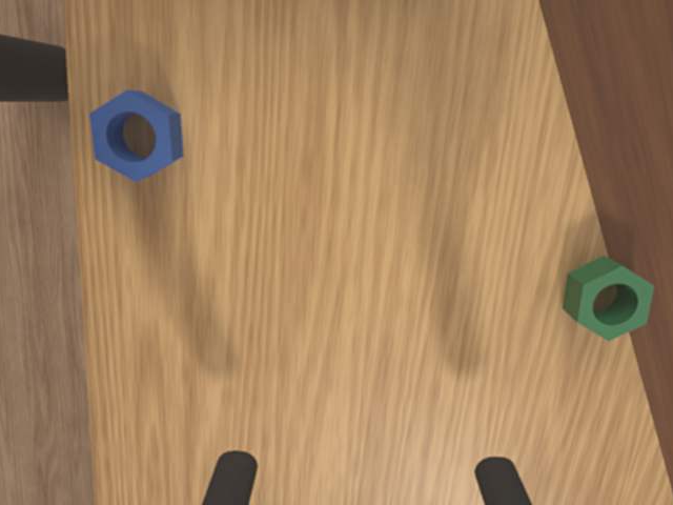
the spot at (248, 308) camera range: 0.149 m.
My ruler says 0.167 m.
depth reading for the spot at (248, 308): 0.167 m.
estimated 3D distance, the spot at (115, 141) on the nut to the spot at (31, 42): 0.866 m.
